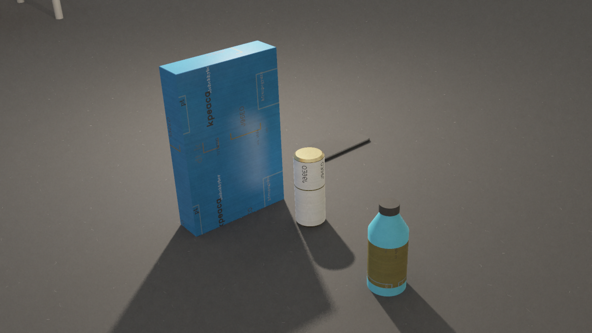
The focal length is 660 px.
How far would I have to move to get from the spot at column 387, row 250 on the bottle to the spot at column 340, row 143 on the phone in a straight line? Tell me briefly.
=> roughly 51.4 centimetres
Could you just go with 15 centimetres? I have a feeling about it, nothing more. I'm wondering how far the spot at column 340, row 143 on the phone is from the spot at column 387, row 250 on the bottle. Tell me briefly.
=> Around 51.4 centimetres, point to point.
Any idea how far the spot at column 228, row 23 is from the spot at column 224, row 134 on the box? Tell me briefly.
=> Around 132.3 centimetres, point to point.
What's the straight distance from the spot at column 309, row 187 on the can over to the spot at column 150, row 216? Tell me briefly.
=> Roughly 30.9 centimetres.
